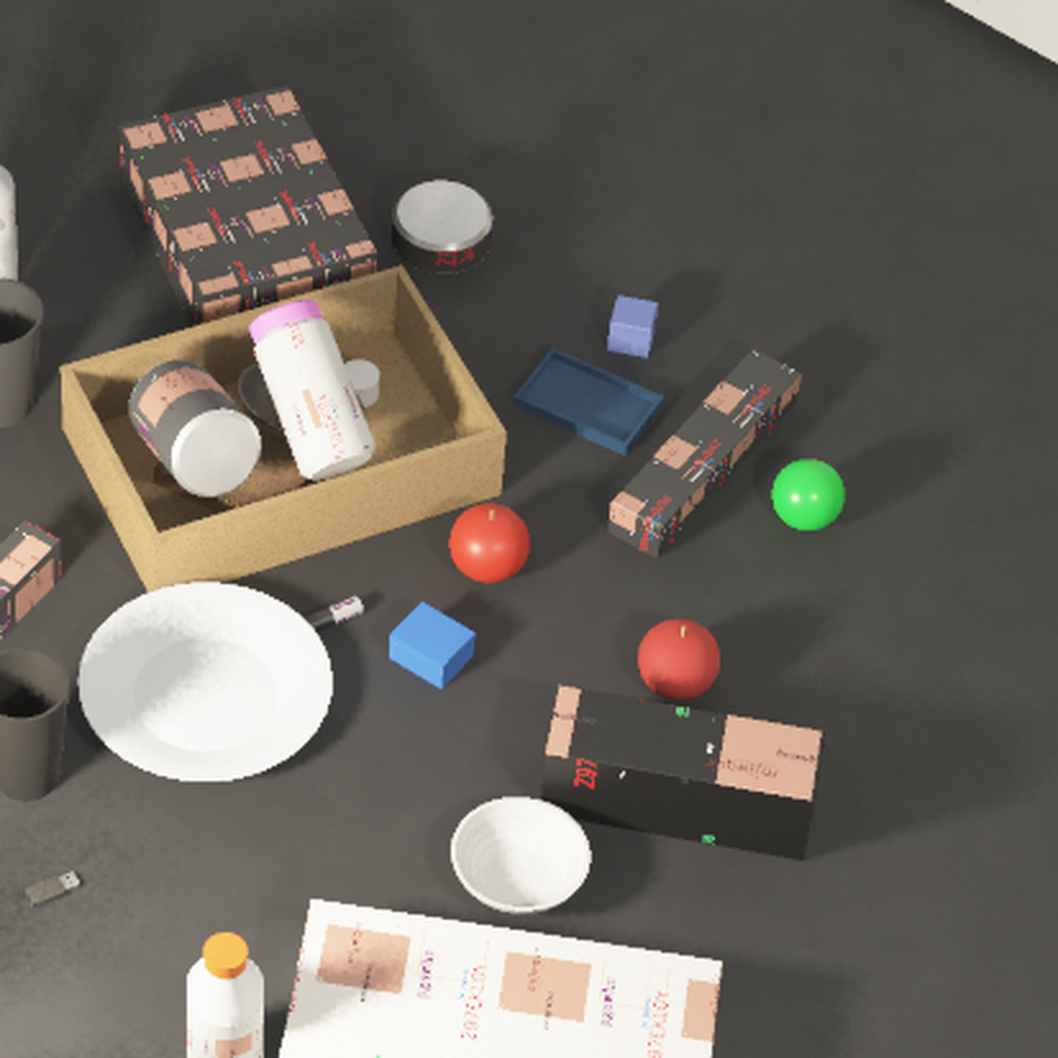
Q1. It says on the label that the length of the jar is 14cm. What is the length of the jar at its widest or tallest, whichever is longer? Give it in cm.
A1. The span of the jar along its longest direction is 14cm.

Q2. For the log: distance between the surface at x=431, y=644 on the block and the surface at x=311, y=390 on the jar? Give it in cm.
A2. The segment joining the surface at x=431, y=644 on the block and the surface at x=311, y=390 on the jar has a length of 22cm.

